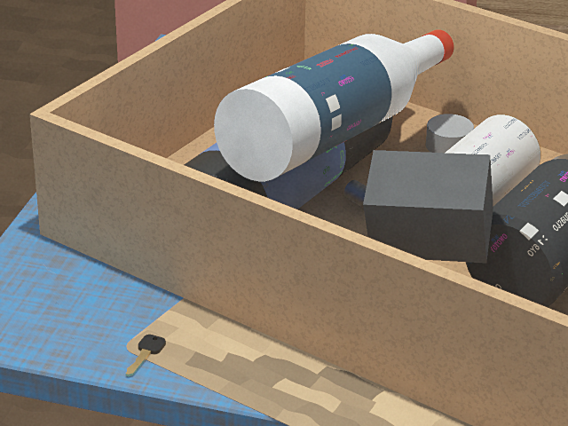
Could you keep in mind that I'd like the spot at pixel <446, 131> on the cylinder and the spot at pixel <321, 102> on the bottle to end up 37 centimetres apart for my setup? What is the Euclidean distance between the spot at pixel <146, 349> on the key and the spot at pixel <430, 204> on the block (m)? 0.25 metres
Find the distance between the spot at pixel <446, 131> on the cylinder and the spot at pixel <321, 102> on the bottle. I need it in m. 0.254 metres
